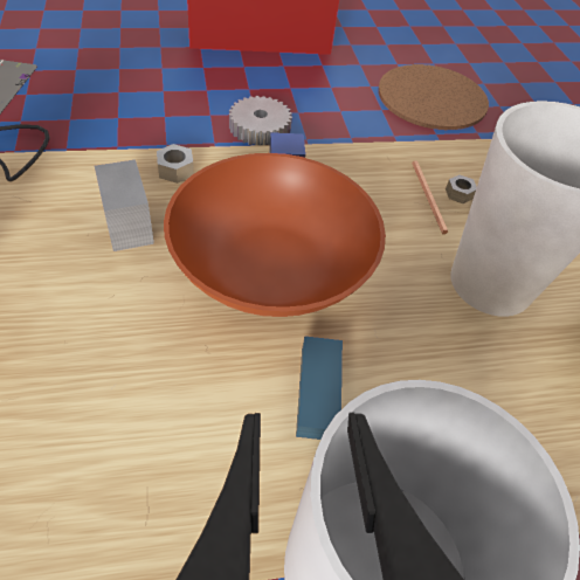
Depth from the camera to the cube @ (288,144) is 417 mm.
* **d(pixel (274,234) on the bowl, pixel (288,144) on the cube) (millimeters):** 78
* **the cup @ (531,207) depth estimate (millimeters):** 286
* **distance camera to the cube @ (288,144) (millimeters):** 417
